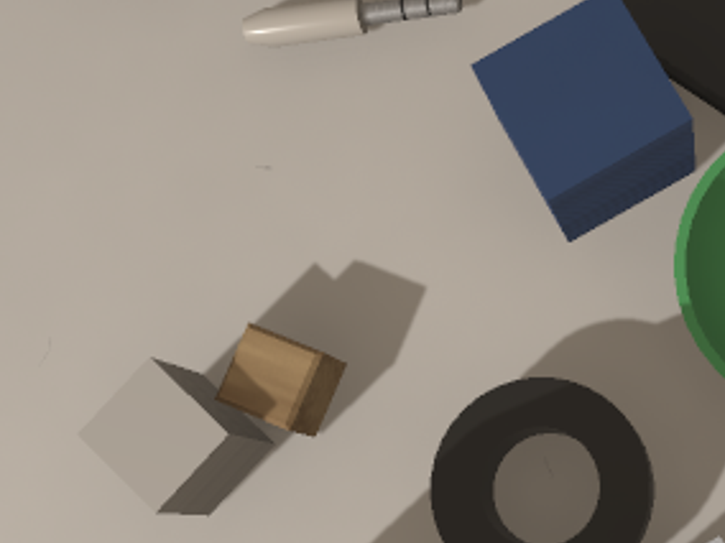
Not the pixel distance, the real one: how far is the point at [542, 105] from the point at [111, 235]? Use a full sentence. The vector from the point at [542, 105] to the point at [111, 235] has a length of 14.4 cm.
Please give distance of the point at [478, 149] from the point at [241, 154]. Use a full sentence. Going straight from the point at [478, 149] to the point at [241, 154] covers 7.2 cm.
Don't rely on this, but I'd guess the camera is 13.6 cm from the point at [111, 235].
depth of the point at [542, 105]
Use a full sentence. The z-distance from the camera to the point at [542, 105] is 29.7 cm.
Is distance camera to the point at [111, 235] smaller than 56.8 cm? yes
